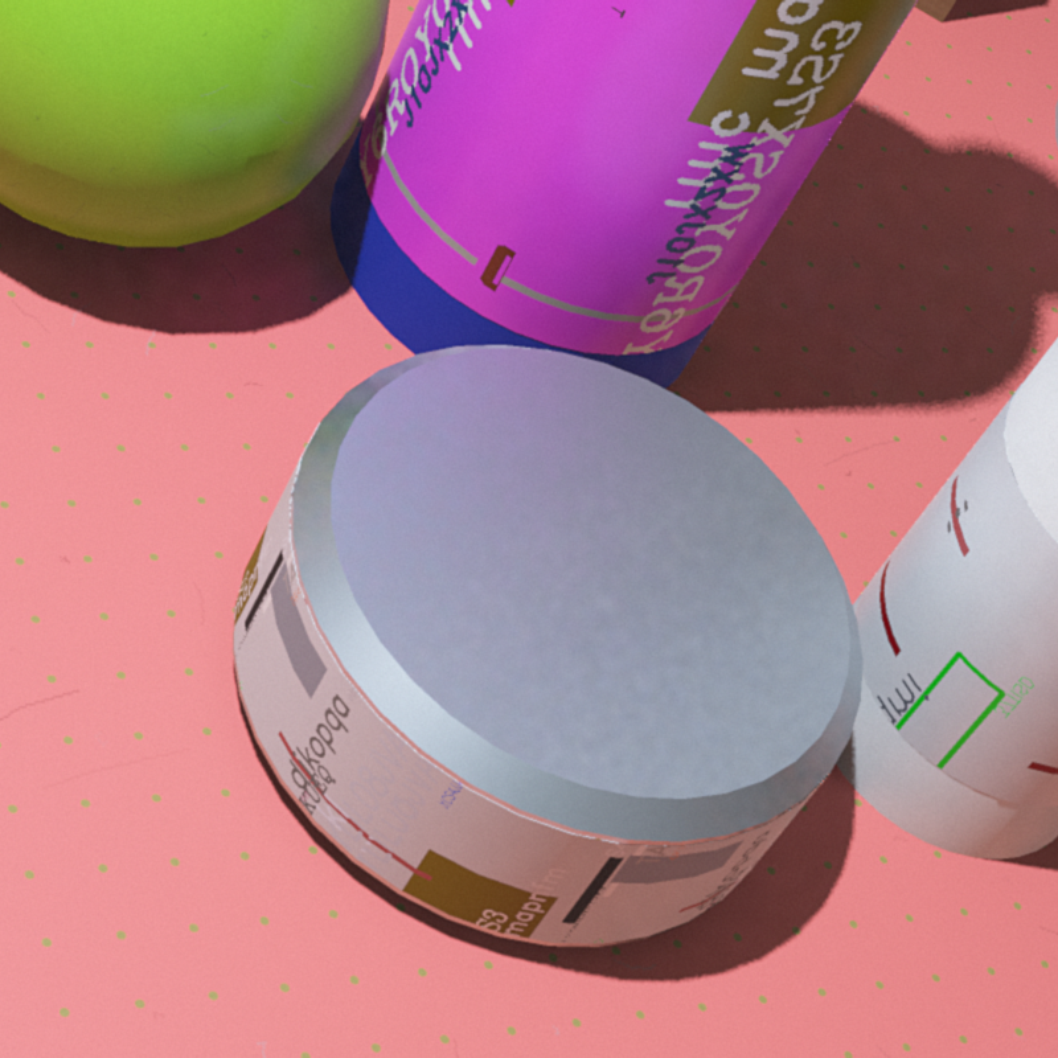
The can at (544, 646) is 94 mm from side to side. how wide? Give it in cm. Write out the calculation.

Real size = 9.4 cm (as stated)
Answer: 9.4 cm
